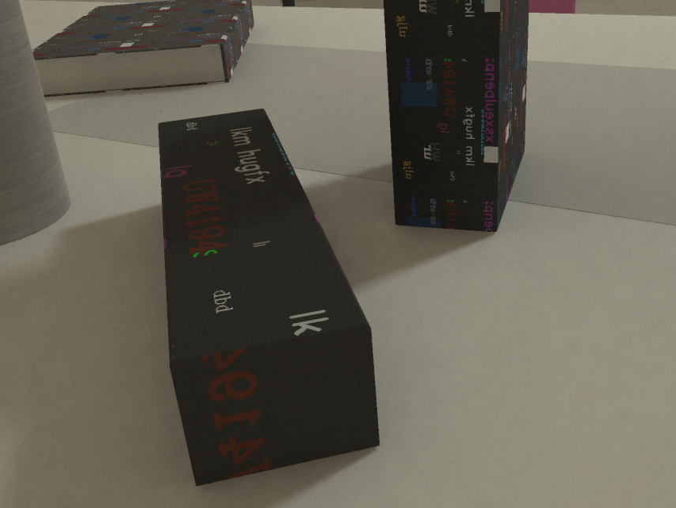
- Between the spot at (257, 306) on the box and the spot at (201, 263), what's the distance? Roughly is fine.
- About 3 cm.
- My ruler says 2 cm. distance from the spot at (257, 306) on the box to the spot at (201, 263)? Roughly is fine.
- It comes to 2 cm.
